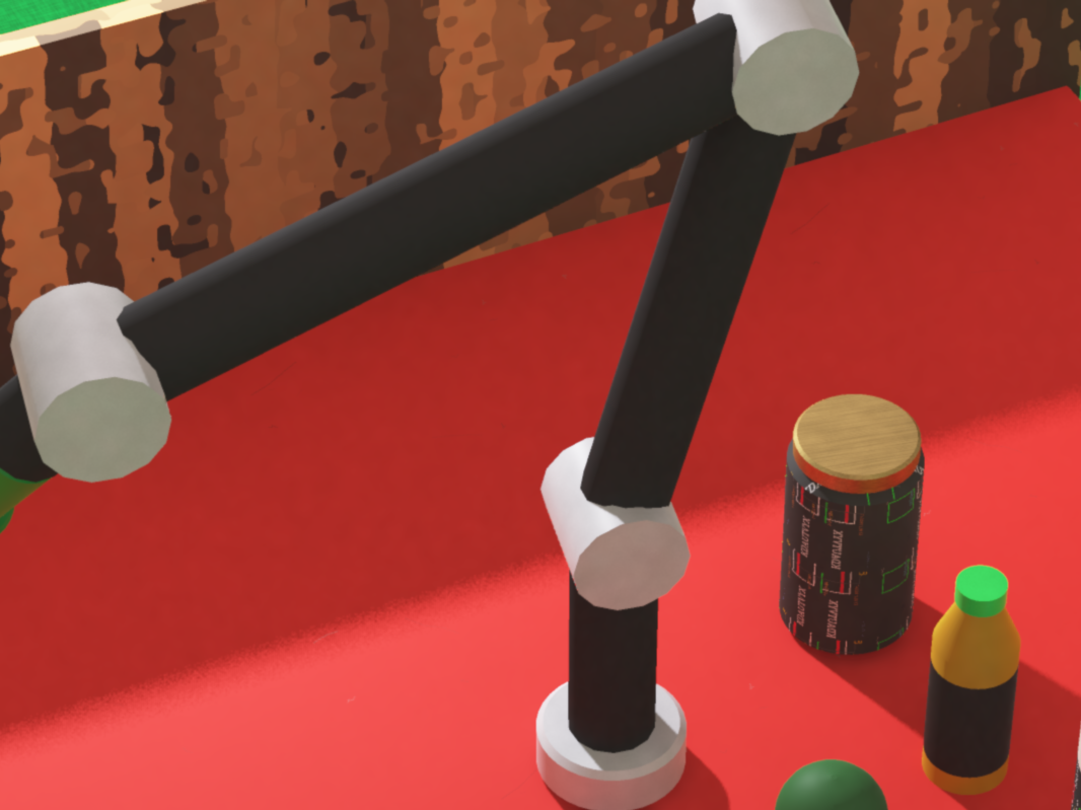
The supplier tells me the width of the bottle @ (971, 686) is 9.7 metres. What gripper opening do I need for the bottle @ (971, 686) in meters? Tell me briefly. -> I think there's been a mix-up: it looks like 0.05 metres, not 9.7 metres.
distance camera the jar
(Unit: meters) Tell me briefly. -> Maybe 2.6 metres.
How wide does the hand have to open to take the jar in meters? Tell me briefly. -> Just about 0.08 metres.
